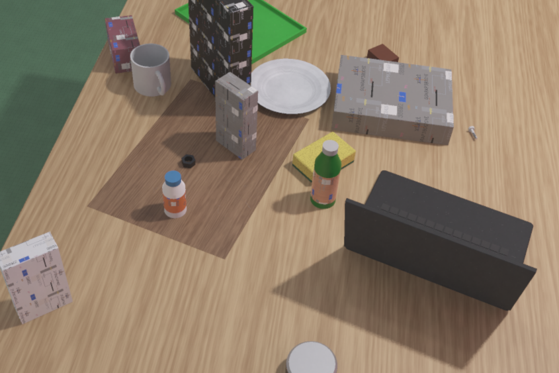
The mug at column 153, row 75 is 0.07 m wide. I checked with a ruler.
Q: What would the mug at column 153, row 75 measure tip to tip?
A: 0.1 m
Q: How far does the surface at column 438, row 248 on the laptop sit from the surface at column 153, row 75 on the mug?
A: 0.66 m
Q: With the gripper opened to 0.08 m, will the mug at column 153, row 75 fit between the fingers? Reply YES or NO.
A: YES
